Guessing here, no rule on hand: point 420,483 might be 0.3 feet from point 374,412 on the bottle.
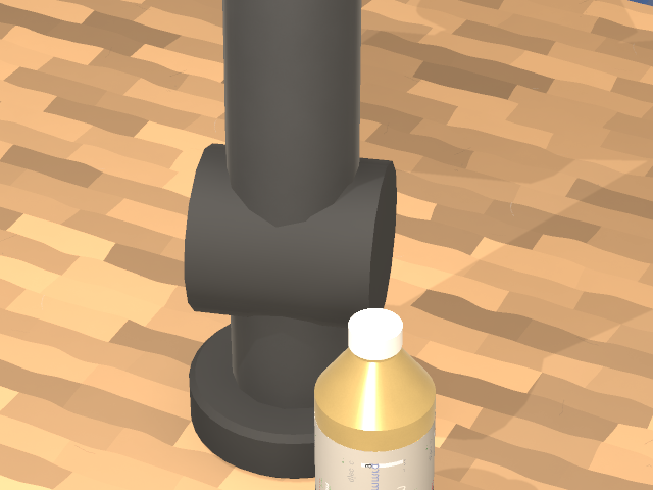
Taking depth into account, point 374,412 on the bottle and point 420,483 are 0.2 feet apart.
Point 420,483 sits 4.5 feet from the camera.
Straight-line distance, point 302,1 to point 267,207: 0.4 feet.
